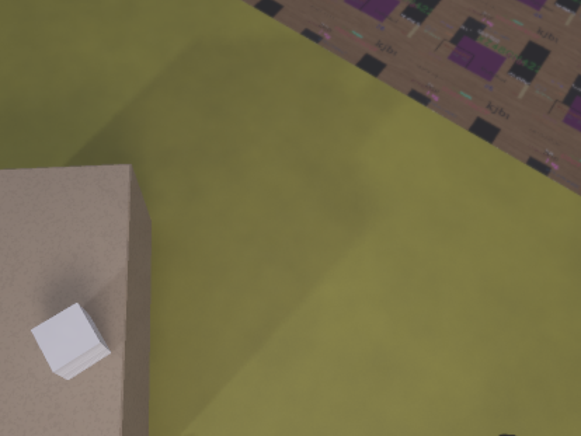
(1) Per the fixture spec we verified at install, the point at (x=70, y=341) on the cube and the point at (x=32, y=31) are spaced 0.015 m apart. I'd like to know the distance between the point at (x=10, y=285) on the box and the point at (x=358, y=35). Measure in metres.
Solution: 1.147 m.
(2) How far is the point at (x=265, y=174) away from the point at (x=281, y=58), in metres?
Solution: 0.098 m.
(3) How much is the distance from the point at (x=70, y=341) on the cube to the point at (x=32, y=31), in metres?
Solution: That 0.015 m doesn't fit this picture. I'd estimate 0.27 m.
